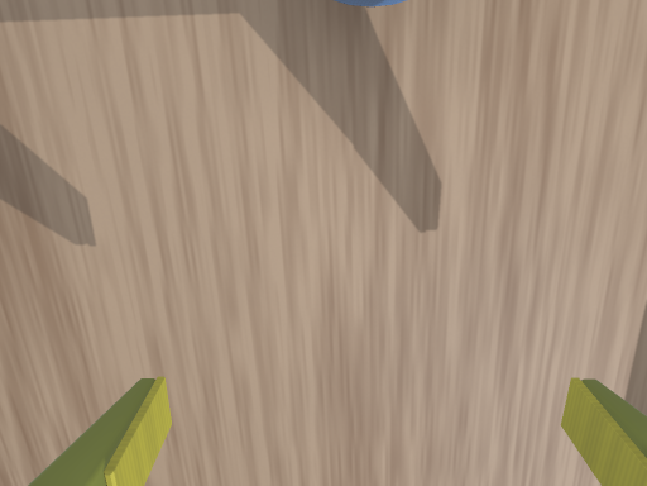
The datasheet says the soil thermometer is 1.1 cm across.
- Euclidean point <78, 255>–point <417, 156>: 11.2 cm
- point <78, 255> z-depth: 14.4 cm
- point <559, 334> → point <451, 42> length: 10.6 cm
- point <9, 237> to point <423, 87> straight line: 13.6 cm
